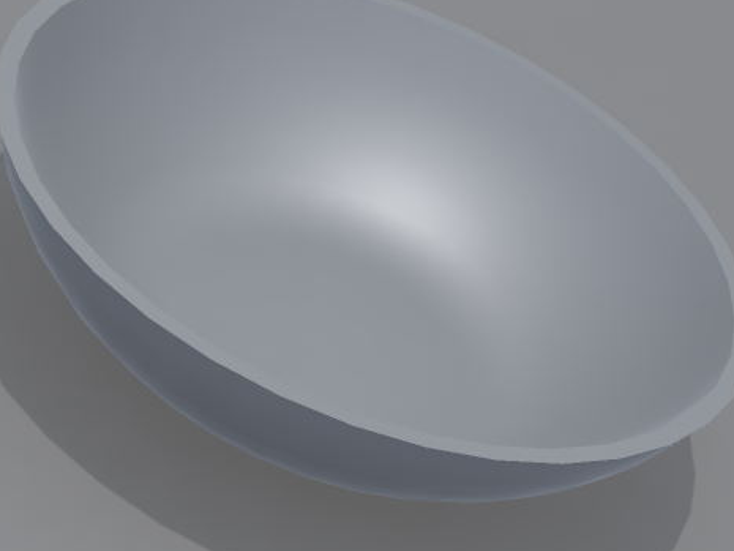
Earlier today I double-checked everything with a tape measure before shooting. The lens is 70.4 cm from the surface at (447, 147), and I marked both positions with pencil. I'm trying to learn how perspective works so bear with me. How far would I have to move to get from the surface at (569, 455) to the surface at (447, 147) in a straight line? 12.6 cm
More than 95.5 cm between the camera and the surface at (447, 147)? no
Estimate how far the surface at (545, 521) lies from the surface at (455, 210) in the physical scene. 8.2 cm
